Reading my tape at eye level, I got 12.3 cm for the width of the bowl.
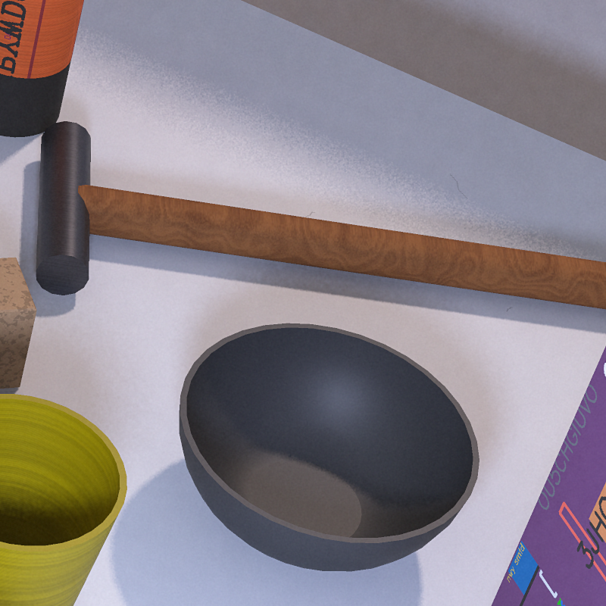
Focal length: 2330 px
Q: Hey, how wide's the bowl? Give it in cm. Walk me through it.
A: Physical span = 12.3 cm (your figure)
No estimate is needed, so the answer is 12.3 cm.
